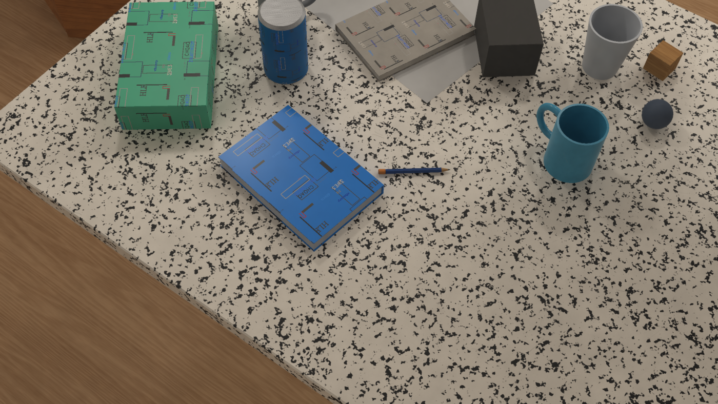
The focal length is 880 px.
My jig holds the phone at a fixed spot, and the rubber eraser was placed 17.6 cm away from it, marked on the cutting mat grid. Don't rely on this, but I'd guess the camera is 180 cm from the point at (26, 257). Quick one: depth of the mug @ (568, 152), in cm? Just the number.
115.3
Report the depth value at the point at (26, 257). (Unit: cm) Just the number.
213.4
